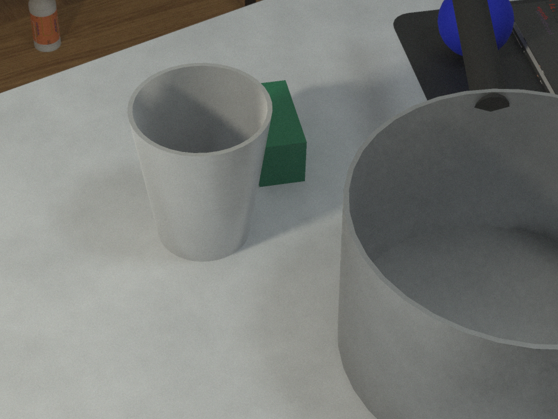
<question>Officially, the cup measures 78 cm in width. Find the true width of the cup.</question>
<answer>That 78 cm doesn't fit this picture. I'd estimate 78 mm.</answer>
